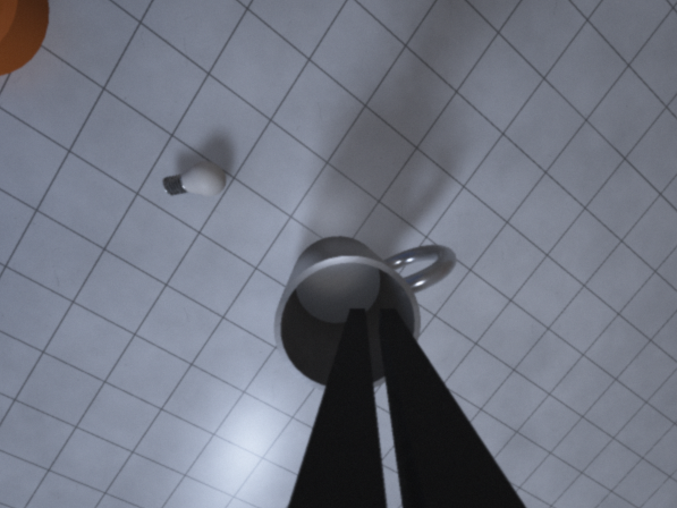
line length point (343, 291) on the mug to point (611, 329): 24 centimetres
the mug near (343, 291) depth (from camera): 21 centimetres
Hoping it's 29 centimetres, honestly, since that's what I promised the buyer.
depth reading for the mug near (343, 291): 21 centimetres
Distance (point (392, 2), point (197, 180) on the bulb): 17 centimetres
